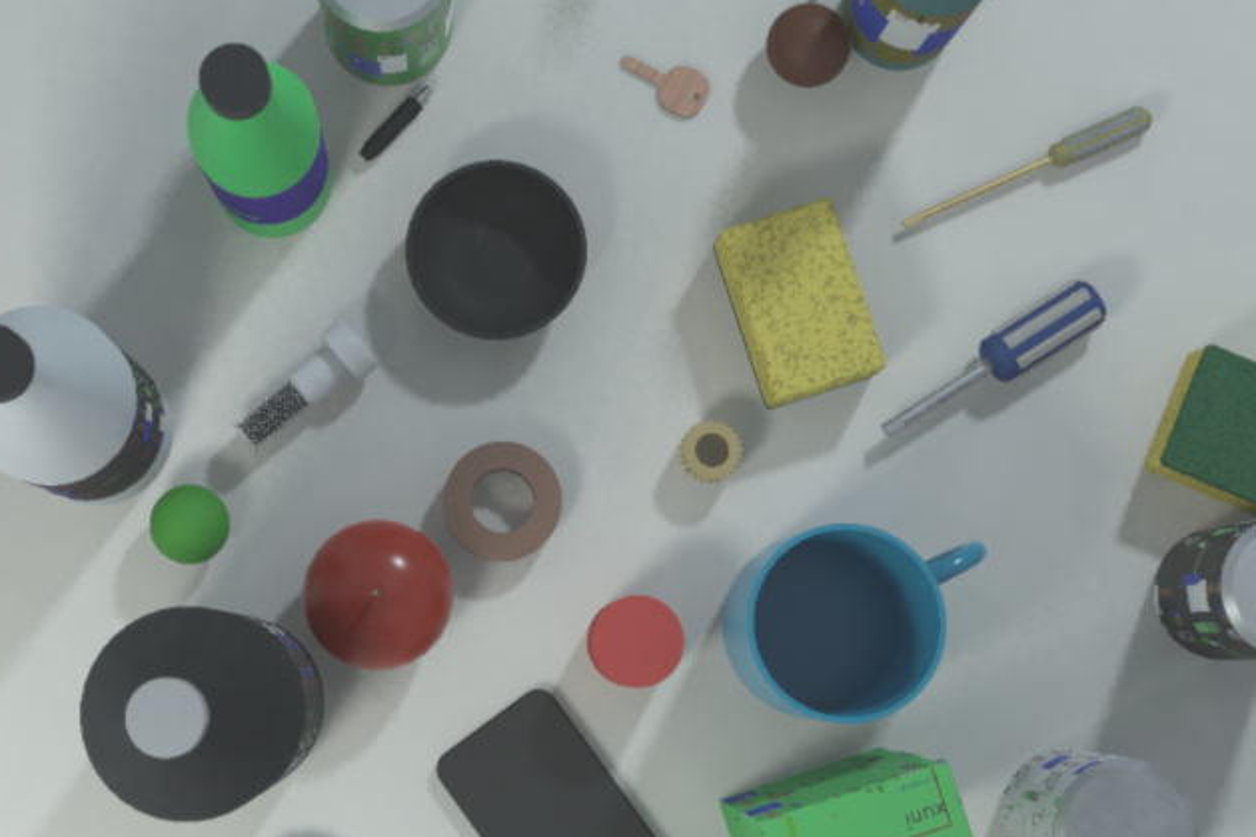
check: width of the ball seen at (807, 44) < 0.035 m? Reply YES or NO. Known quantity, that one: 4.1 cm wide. NO.
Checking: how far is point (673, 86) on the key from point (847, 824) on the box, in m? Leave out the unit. 0.409
